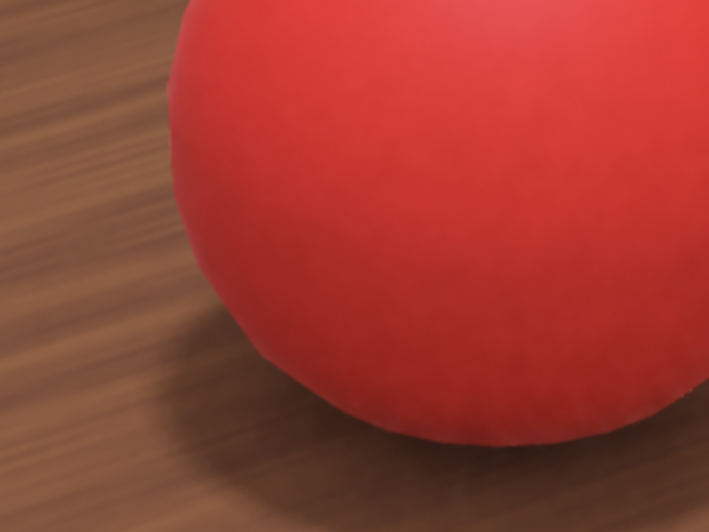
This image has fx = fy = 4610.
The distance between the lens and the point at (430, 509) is 50.3cm.
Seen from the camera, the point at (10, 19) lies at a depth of 61.8cm.
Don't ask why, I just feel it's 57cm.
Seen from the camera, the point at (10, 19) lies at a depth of 61.8cm.
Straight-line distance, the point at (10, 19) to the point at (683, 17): 16cm.
